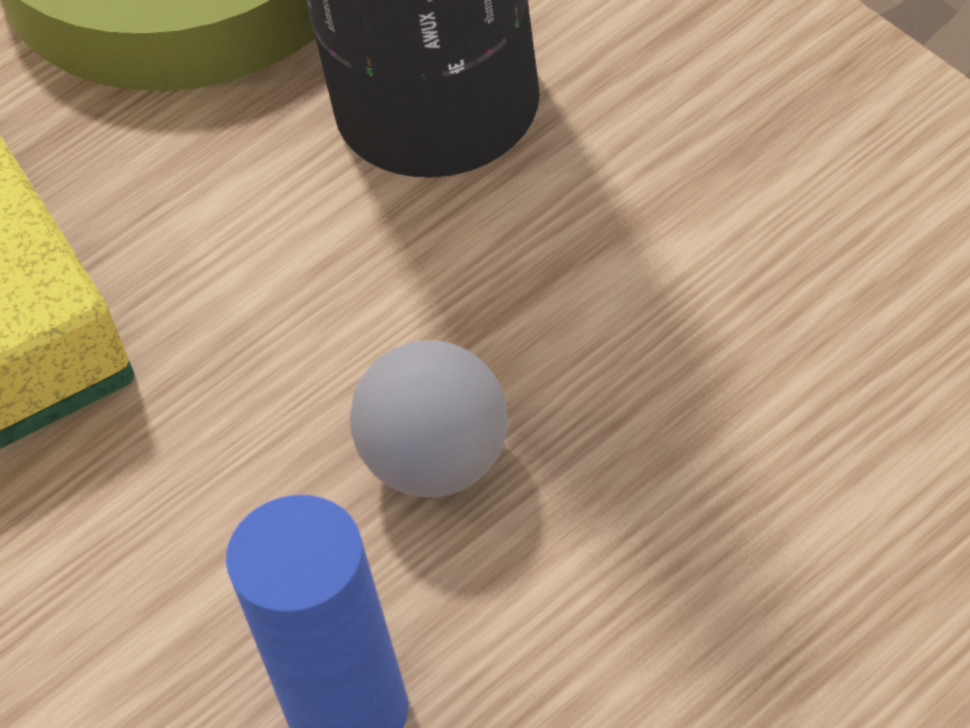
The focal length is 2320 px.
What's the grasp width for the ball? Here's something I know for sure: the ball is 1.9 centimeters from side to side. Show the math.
True size ~ 1.9 cm (as stated)
Answer: 1.9 cm
